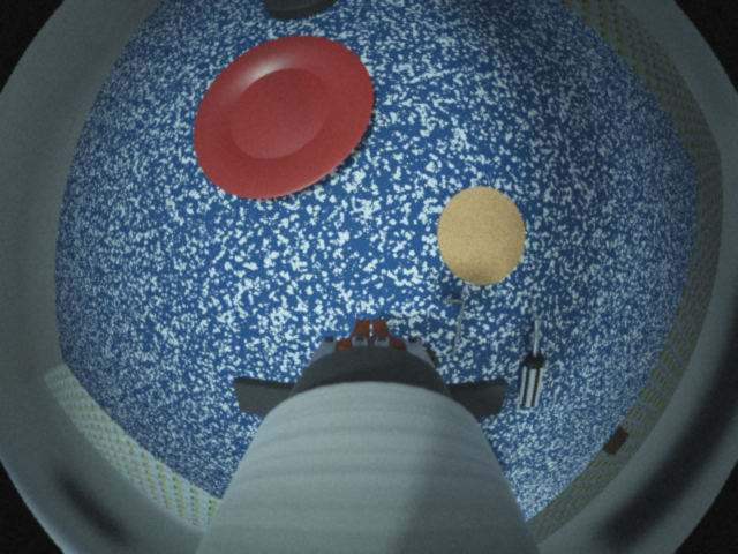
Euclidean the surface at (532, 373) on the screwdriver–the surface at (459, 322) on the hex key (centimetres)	10
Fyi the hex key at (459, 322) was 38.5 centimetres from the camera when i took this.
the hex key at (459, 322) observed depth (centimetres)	38.5
